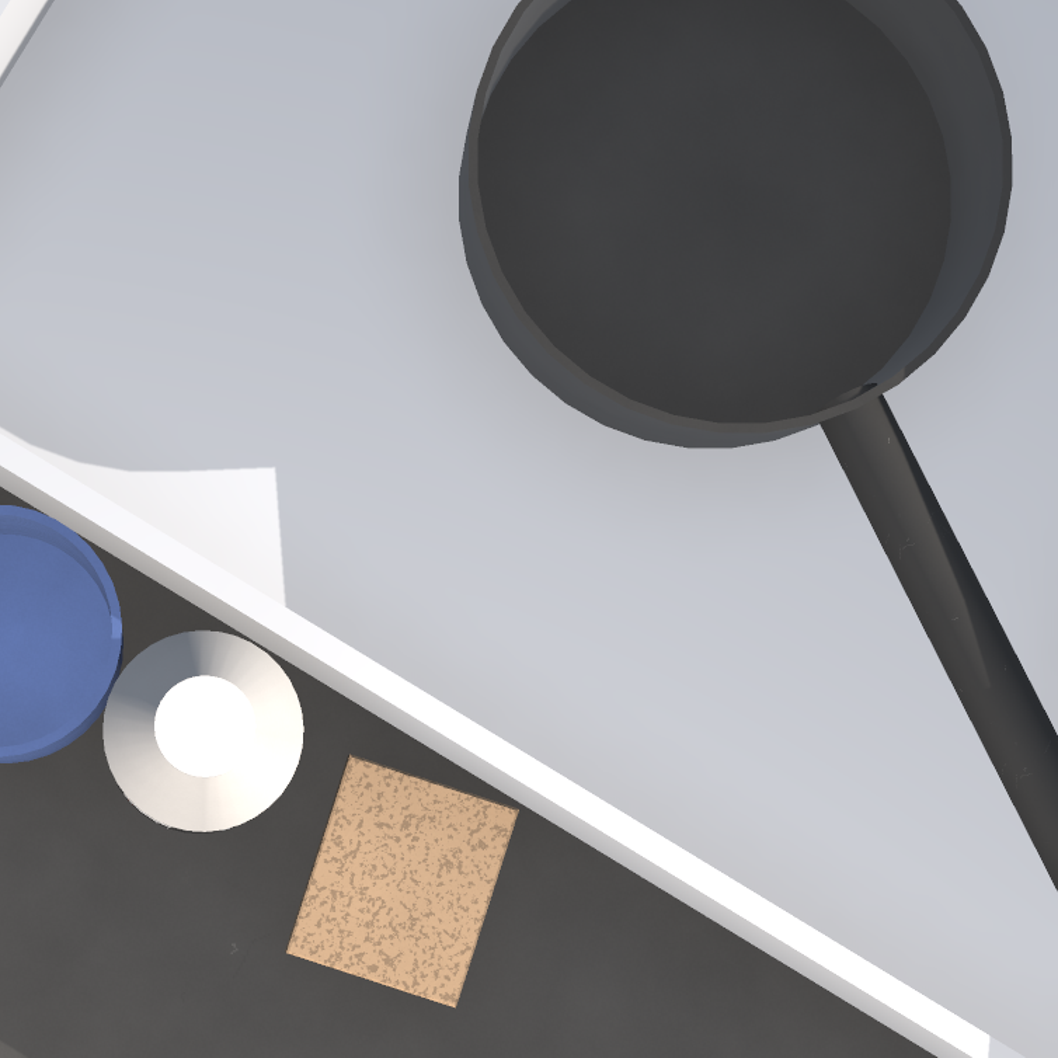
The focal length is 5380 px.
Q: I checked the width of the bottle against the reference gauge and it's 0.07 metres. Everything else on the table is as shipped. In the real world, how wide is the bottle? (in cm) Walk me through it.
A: Actual size = 7.0 cm (from the question)
There's nothing to calculate: the width is 7.0 cm.
